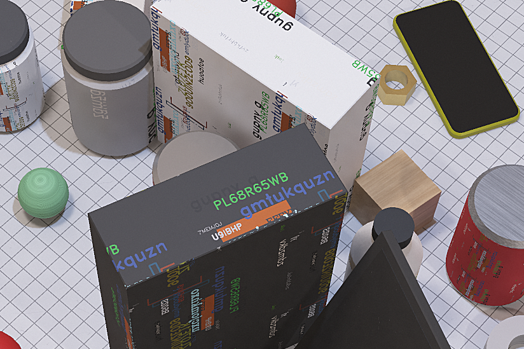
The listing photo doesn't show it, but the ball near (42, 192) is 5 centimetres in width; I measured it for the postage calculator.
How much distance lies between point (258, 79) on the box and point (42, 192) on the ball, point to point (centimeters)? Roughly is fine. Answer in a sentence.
It comes to 27 centimetres.
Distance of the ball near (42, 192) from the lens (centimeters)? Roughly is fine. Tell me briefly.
125 centimetres from the camera.
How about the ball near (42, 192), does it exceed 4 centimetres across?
Yes
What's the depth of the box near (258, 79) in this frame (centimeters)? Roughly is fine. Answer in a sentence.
The depth is 111 centimetres.
